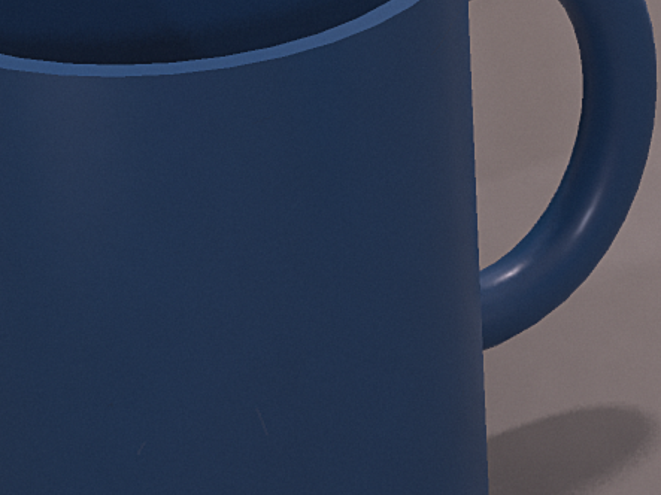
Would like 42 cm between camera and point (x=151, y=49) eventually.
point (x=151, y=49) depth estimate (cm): 52
